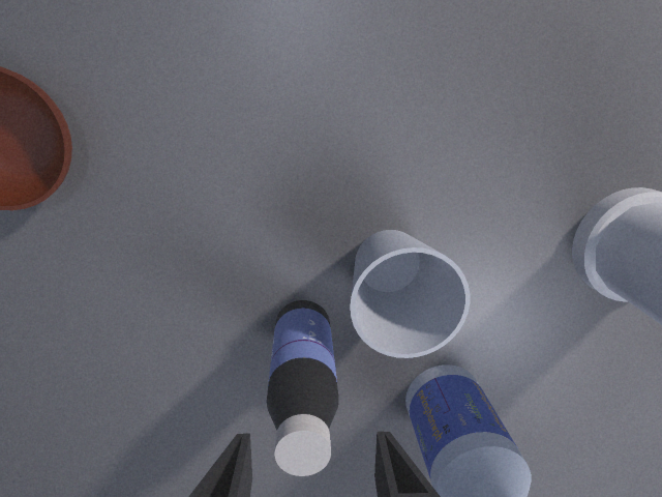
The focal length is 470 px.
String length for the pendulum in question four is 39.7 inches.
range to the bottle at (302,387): 10.7 inches
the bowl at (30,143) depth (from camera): 12.8 inches
